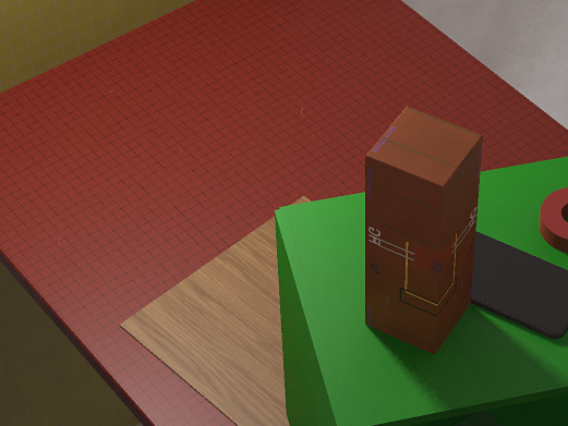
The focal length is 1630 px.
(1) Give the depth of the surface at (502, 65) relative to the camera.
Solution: About 3.48 metres
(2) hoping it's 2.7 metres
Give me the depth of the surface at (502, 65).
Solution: About 3.48 metres
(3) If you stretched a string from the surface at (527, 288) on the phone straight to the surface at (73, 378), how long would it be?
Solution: About 1.32 metres
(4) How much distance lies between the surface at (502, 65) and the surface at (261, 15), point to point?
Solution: About 1.28 metres
